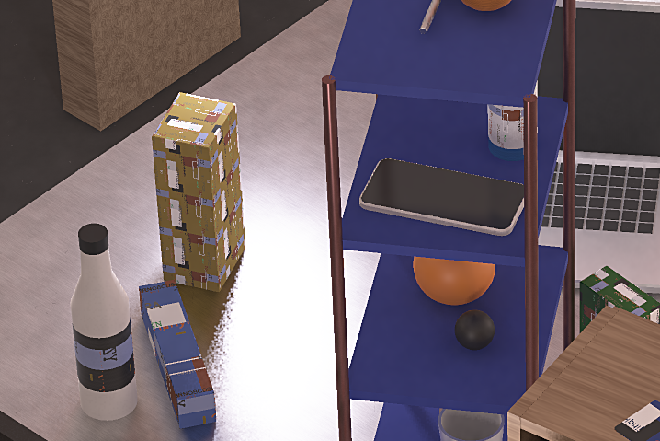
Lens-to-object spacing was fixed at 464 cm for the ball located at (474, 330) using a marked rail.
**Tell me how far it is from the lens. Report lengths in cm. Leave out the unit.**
464

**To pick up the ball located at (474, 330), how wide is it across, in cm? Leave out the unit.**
4

